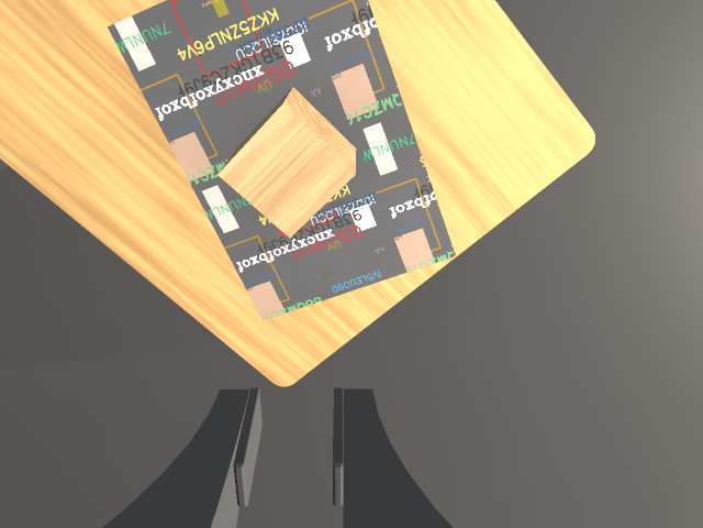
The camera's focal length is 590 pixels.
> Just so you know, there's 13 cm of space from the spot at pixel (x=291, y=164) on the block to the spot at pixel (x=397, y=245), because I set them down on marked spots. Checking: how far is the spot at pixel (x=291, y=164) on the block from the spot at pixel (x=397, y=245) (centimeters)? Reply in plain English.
According to the information above, 13 cm.
